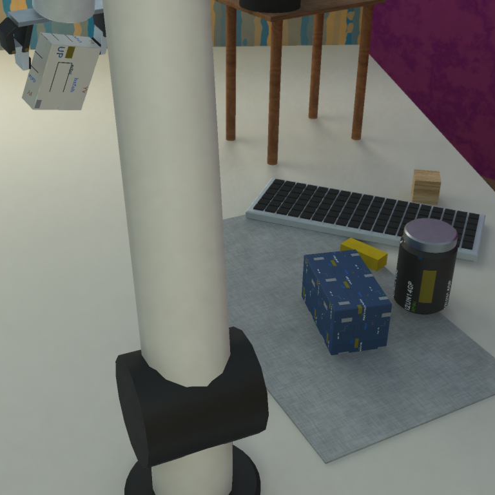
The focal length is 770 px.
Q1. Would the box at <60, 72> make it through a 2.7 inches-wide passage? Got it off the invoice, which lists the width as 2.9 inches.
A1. No.

